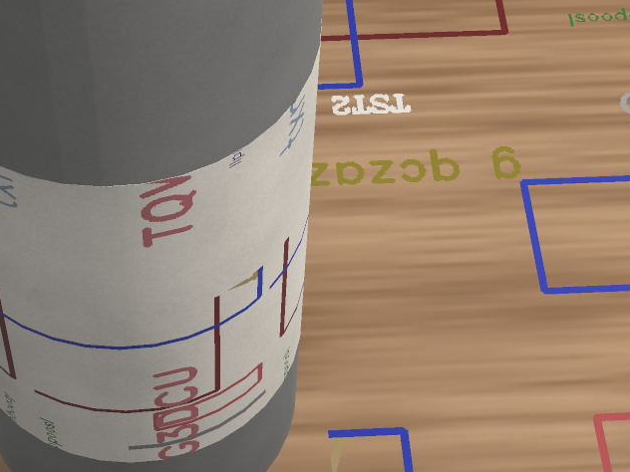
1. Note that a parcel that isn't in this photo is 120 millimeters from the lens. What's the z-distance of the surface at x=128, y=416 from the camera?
Approx. 389 millimeters.
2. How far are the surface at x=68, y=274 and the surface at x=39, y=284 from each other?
Approx. 10 millimeters.
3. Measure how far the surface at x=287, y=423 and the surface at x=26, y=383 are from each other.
Approx. 90 millimeters.
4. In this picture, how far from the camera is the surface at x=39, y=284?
Approx. 347 millimeters.
